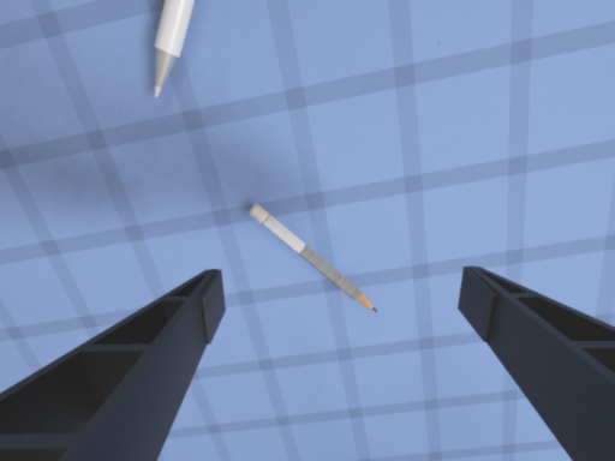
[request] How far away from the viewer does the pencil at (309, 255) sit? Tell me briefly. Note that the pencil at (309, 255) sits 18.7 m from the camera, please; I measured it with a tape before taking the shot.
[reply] I think there's been a mix-up: it looks like 18.7 cm, not 18.7 m.
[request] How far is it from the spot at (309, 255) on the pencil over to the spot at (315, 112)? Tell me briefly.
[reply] The distance is about 7.7 cm.
